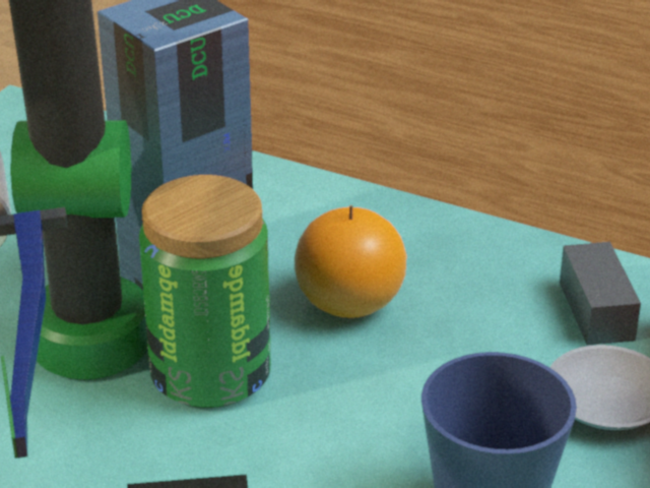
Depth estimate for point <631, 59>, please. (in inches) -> 55.5 in, roughly.
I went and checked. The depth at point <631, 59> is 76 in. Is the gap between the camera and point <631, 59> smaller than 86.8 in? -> Yes.
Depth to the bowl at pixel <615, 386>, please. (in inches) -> That's 52.7 in.
